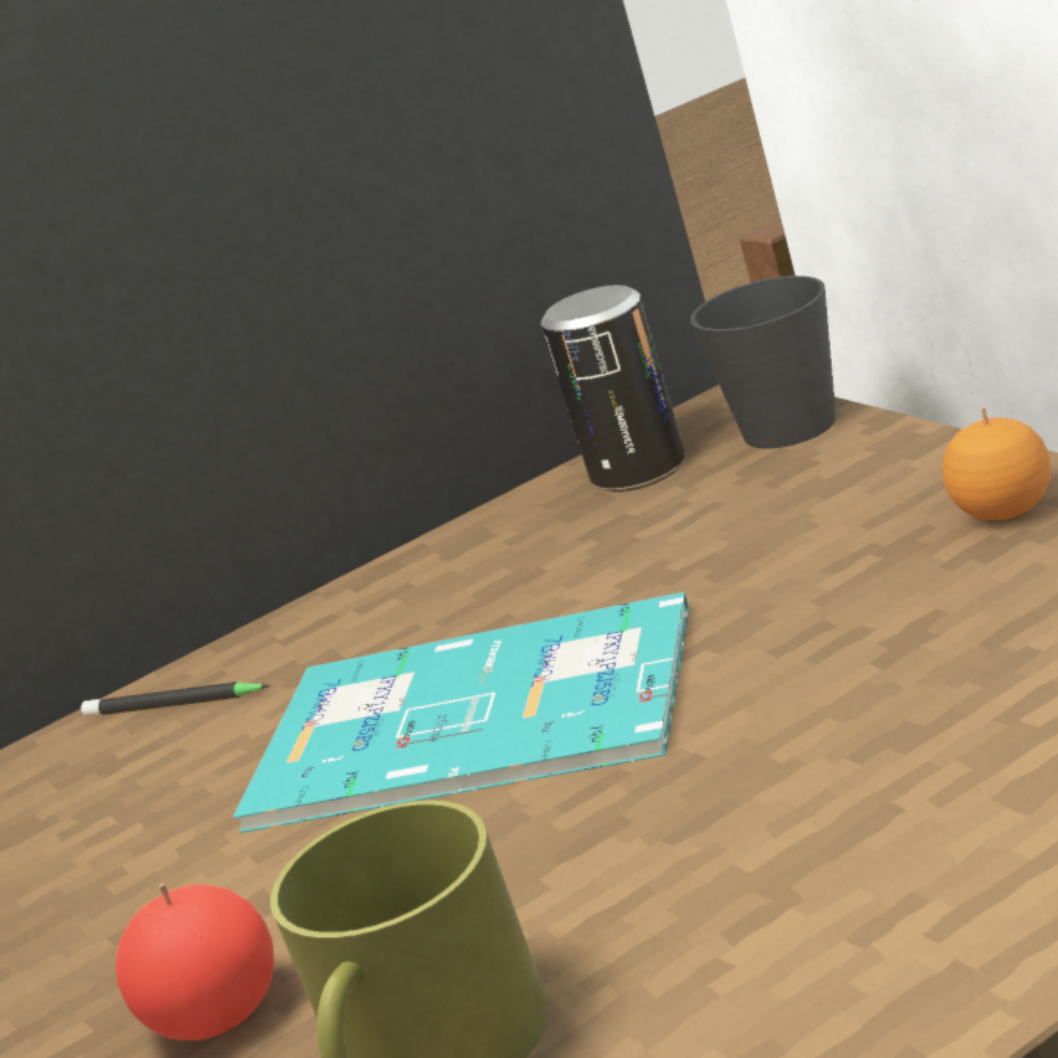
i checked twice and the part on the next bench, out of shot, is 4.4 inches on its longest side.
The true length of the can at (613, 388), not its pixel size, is 5.1 inches.
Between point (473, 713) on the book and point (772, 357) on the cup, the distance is 13.3 inches.
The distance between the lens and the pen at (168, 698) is 47 inches.
